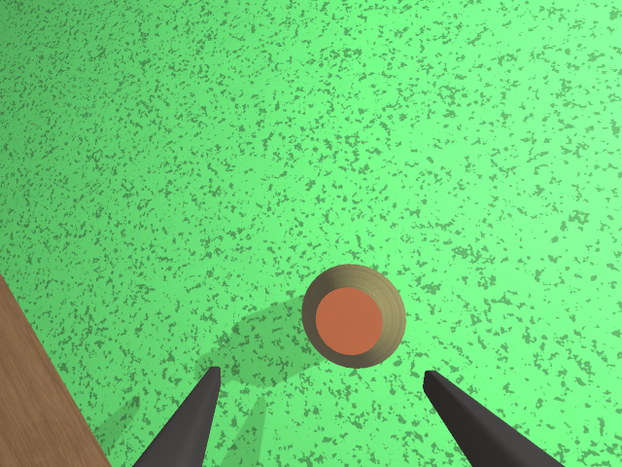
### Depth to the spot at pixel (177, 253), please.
0.383 m

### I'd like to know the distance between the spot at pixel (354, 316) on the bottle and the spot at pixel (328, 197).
0.241 m

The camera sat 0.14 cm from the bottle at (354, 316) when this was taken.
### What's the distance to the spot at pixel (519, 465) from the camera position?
0.098 m

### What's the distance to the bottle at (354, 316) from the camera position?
Roughly 0.142 m. The 0.14 cm figure must have the wrong number or unit.

